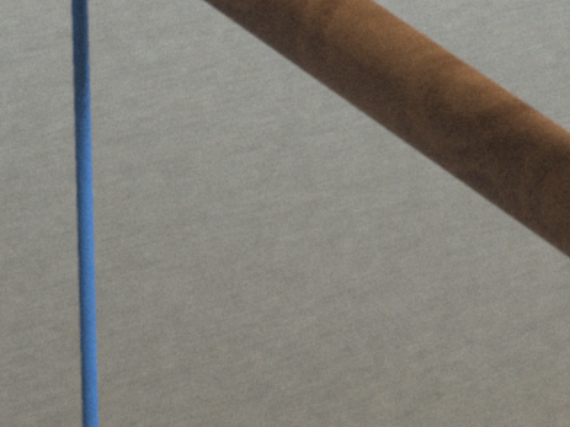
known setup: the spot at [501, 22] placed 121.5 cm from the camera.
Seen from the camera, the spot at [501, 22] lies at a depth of 121.5 cm.
